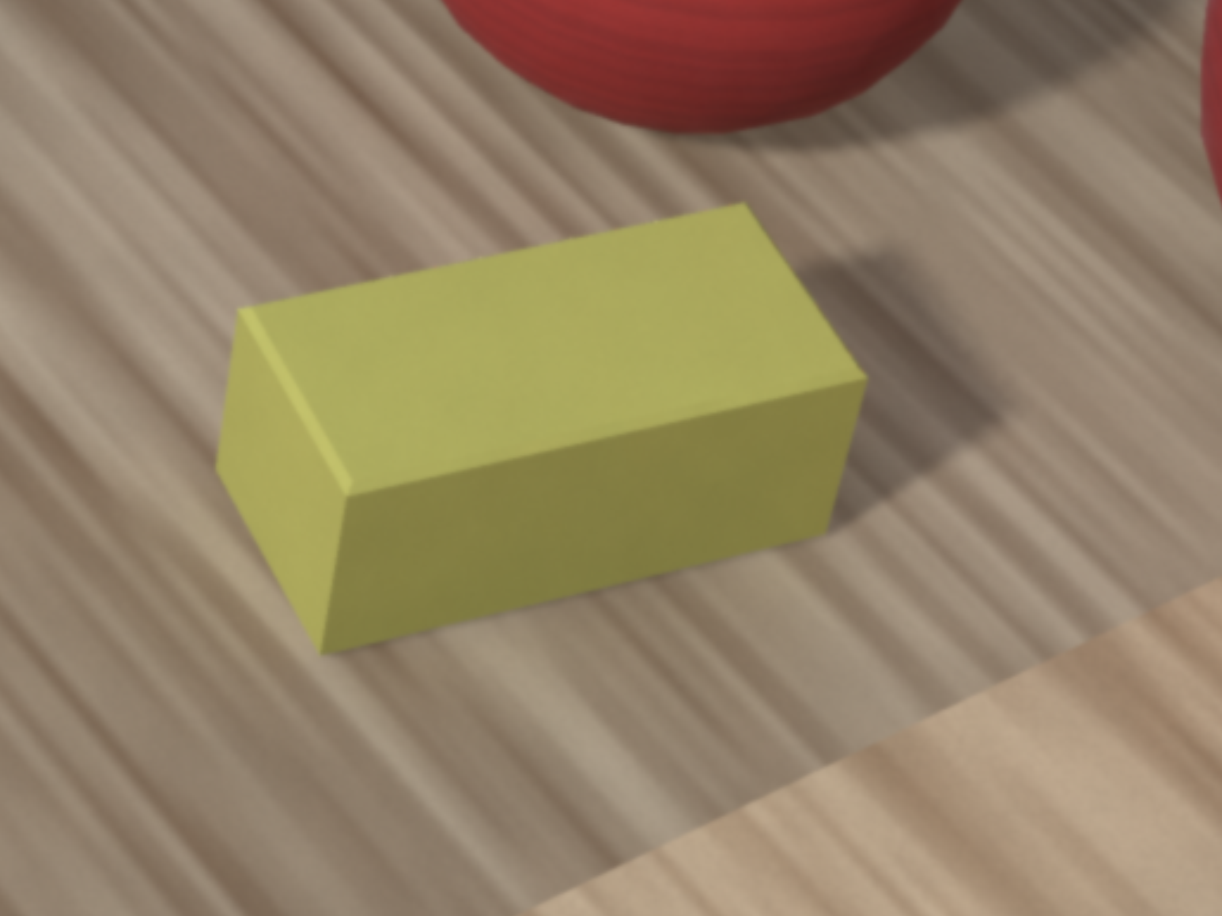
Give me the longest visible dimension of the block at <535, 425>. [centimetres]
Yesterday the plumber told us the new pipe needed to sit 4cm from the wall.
6.1

